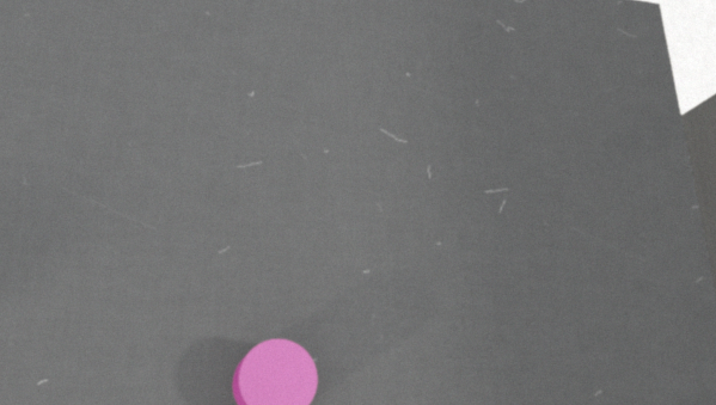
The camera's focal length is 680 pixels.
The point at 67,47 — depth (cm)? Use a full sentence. Measured from the camera, the point at 67,47 is 26.8 cm away.
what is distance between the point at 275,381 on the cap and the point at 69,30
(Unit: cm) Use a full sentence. From the point at 275,381 on the cap to the point at 69,30 it is 16.3 cm.
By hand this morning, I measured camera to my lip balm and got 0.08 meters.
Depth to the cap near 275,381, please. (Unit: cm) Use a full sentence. Relative to the camera, the cap near 275,381 sits at a depth of 22.6 cm.
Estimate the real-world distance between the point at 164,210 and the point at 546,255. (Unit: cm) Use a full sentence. The Euclidean distance from the point at 164,210 to the point at 546,255 measures 16.1 cm.
